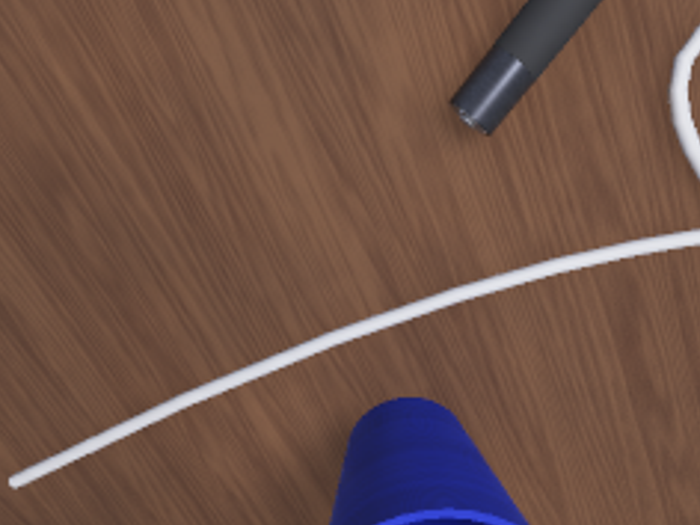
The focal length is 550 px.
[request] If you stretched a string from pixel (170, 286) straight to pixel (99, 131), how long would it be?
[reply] The direct distance between pixel (170, 286) and pixel (99, 131) works out to 5.9cm.
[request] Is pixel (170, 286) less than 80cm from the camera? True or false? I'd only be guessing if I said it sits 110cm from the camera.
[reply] True.
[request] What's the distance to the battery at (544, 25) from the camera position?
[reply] The battery at (544, 25) sits 17.7cm from the camera.
